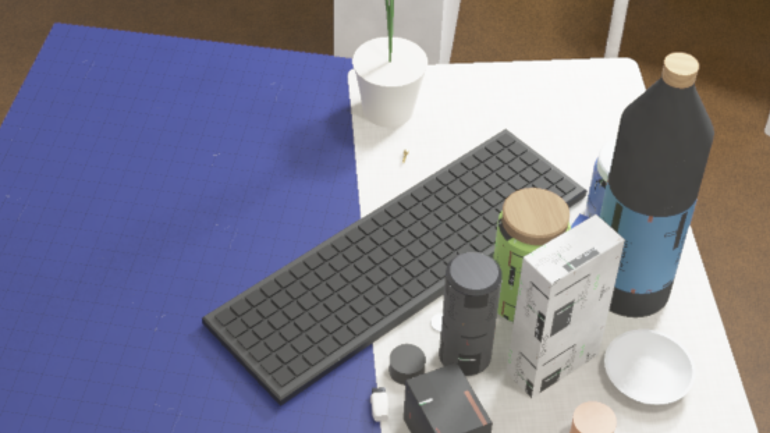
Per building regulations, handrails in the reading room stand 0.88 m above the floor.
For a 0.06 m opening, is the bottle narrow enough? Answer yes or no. No.
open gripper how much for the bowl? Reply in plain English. The true width of the bowl is 0.09 m.
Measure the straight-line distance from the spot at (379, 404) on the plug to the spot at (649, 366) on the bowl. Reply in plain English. A straight line from the spot at (379, 404) on the plug to the spot at (649, 366) on the bowl would be 0.27 m long.
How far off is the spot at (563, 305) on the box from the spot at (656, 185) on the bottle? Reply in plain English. The 3D distance between the spot at (656, 185) on the bottle and the spot at (563, 305) on the box comes to 0.14 m.
